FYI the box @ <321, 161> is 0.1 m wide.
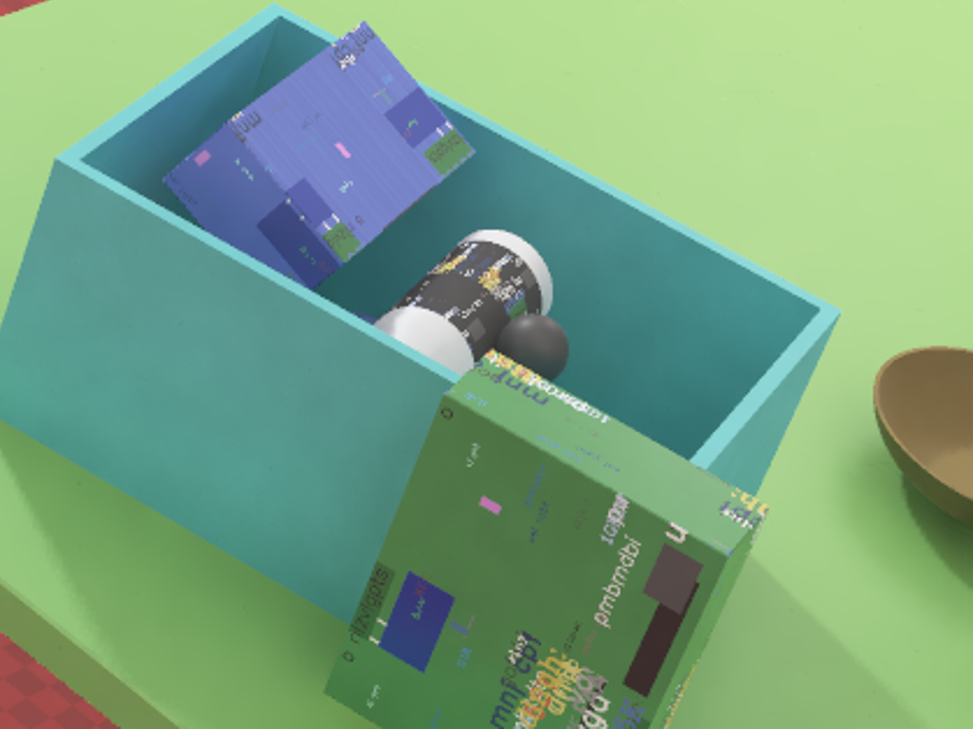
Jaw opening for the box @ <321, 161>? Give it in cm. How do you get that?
Physical size = 10.0 cm (from the question)
No estimate is needed, so the answer is 10.0 cm.
